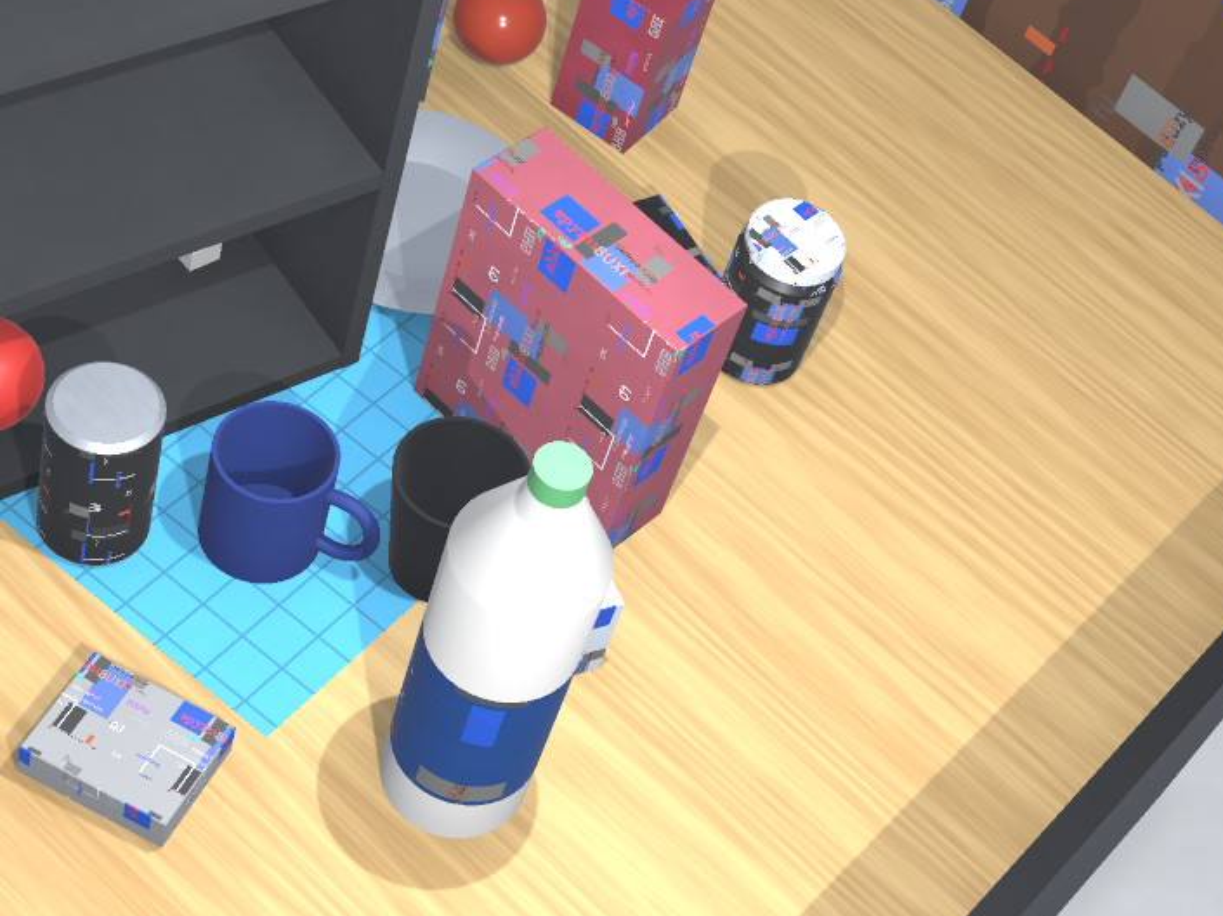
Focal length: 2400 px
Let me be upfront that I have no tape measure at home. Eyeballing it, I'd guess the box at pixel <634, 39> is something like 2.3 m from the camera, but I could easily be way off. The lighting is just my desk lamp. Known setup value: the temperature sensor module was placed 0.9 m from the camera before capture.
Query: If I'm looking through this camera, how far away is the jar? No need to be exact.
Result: 1.6 m
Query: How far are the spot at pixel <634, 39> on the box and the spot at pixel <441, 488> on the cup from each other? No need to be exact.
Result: 0.4 m
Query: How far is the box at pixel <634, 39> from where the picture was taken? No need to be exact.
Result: 1.7 m
